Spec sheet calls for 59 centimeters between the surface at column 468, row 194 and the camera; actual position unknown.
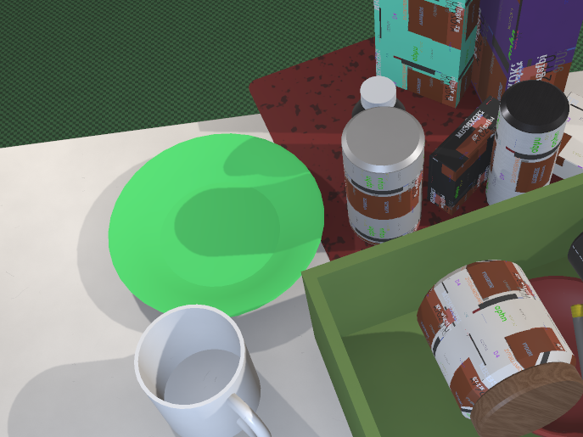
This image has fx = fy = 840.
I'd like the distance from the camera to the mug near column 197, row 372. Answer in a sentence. Relative to the camera, the mug near column 197, row 372 sits at a depth of 70.1 centimeters.
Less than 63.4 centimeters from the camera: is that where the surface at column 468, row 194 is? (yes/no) no
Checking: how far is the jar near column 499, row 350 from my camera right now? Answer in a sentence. The scene depth at the jar near column 499, row 350 is 55 centimeters.
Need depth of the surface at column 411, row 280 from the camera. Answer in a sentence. The distance from the camera to the surface at column 411, row 280 is 65.9 centimeters.
